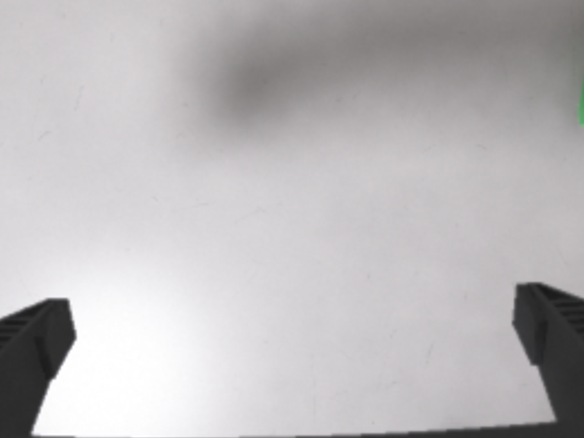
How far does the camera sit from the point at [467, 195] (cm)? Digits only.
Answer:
23
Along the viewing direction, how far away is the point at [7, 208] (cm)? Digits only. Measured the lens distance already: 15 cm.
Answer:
15
